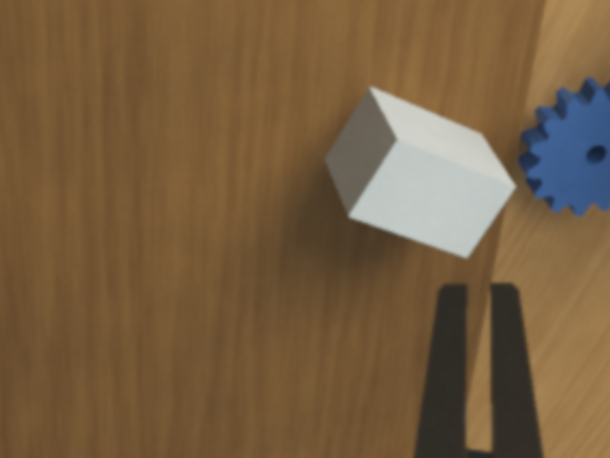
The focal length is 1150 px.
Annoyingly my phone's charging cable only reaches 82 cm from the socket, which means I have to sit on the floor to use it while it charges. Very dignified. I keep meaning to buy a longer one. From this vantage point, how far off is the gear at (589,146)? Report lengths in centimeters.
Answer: About 36 cm
